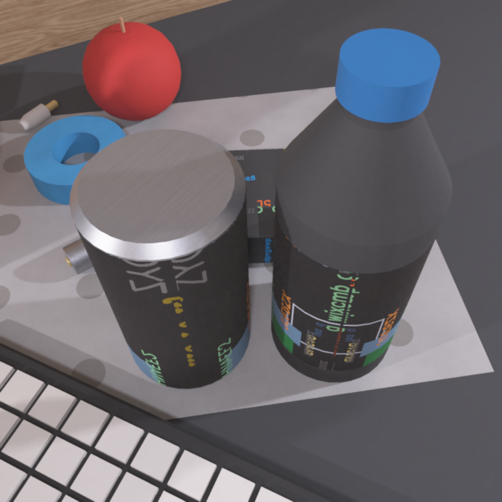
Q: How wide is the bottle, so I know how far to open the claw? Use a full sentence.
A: The width across the bottle works out to 64 millimeters.
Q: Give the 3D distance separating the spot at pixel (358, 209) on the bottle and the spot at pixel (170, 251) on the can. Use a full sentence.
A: The spot at pixel (358, 209) on the bottle and the spot at pixel (170, 251) on the can are 65 millimeters apart.
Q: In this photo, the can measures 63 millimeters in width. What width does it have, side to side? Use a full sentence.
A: Width-wise, the can comes in at 63 millimeters.
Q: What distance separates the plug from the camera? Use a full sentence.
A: The distance from the camera to the plug is 393 millimeters.
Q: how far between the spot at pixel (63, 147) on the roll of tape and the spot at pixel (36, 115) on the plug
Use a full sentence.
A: Taking depth into account, the spot at pixel (63, 147) on the roll of tape and the spot at pixel (36, 115) on the plug are 45 millimeters apart.
